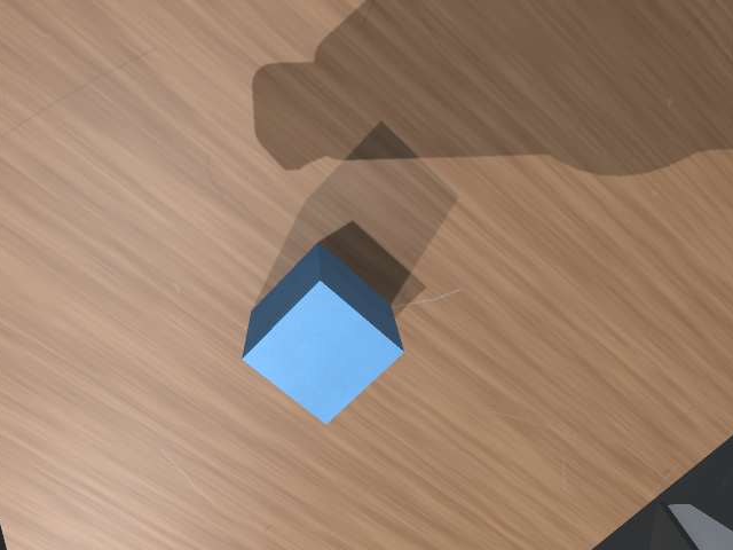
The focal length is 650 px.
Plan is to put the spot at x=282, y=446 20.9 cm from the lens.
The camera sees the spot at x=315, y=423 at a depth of 27.1 cm.
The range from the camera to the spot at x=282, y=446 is 27.4 cm.
